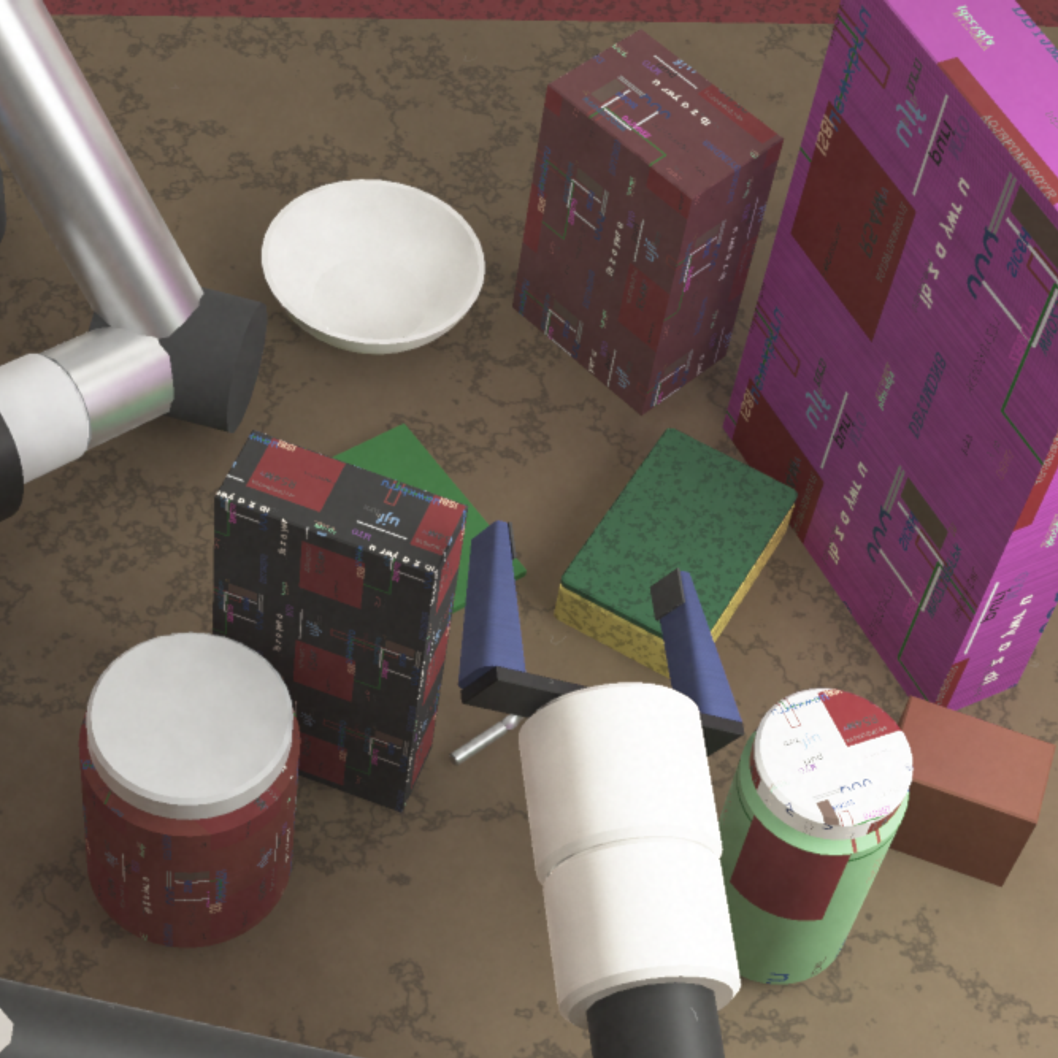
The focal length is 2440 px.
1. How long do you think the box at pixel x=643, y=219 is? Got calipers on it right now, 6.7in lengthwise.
6.7in, as you mentioned.
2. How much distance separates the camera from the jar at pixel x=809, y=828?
37.5in.
